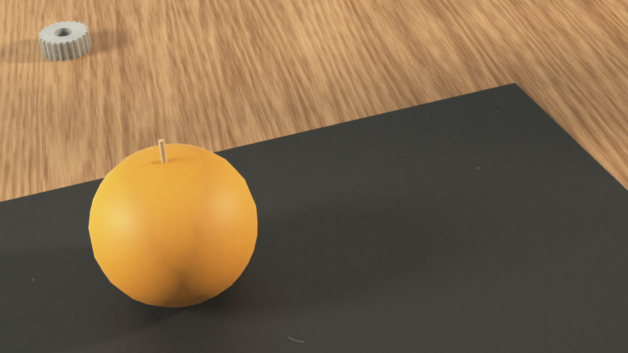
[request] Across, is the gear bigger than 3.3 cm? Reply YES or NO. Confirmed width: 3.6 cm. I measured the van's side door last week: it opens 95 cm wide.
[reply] YES.
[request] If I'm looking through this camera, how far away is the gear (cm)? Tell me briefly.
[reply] 77.3 cm.
